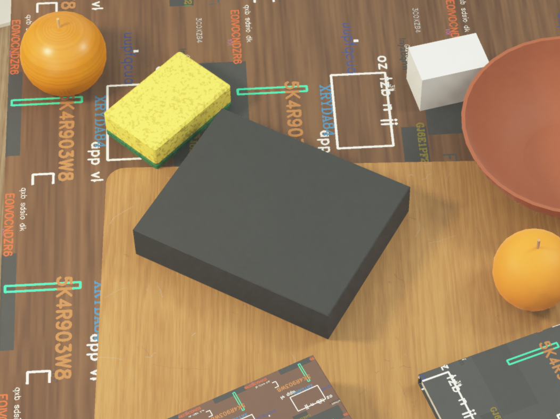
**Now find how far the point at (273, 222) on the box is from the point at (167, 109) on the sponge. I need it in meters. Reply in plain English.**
My estimate is 0.15 meters.

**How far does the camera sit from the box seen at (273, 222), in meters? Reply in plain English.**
Somewhere near 1.52 meters.

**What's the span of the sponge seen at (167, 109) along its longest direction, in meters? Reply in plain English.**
It comes to about 0.1 meters.

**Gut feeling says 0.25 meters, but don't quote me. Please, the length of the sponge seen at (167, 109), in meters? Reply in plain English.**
Looks like 0.1 meters.

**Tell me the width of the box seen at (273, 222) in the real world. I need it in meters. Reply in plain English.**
0.18 meters or so.

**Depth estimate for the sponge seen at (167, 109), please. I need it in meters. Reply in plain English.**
Somewhere near 1.59 meters.

